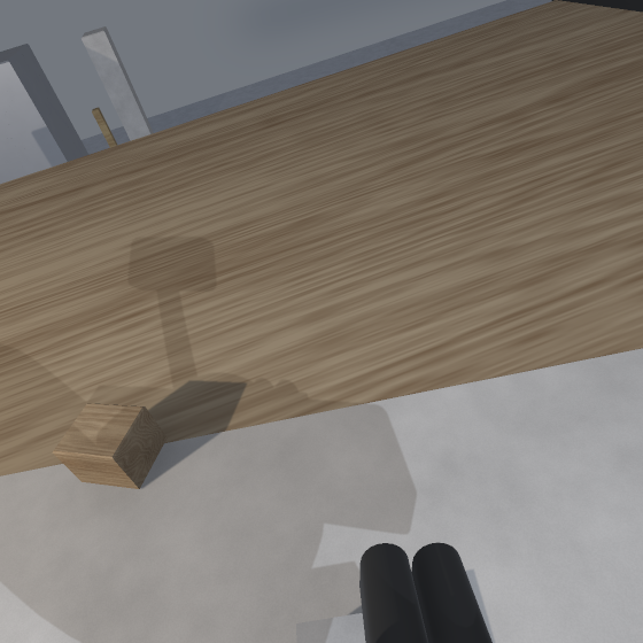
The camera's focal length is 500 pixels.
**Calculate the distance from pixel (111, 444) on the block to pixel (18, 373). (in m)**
0.193 m

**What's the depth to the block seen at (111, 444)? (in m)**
0.291 m

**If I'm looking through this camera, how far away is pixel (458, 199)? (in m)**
0.476 m

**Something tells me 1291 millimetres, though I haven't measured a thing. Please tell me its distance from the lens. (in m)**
0.476 m

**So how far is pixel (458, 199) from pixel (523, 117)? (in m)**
0.187 m

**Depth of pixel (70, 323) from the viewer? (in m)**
0.467 m

